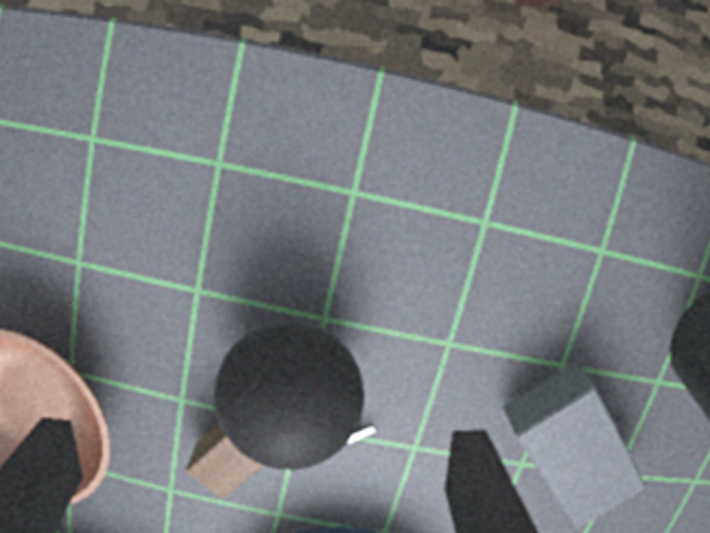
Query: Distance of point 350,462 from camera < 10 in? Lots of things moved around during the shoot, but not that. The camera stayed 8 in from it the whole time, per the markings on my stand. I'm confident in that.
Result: yes
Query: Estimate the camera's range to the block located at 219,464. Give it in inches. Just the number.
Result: 7
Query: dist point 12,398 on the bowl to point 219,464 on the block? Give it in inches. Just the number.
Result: 3
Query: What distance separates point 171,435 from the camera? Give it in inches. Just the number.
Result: 8
